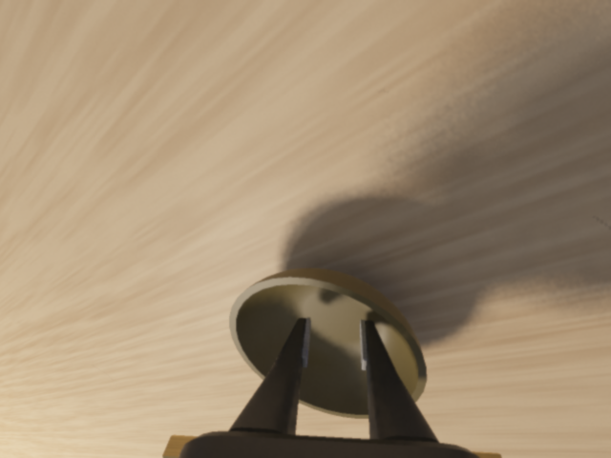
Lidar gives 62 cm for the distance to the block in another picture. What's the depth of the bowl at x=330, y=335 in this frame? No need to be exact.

Roughly 15 cm

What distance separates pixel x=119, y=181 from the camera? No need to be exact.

Roughly 15 cm

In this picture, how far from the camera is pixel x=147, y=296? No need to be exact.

Roughly 20 cm

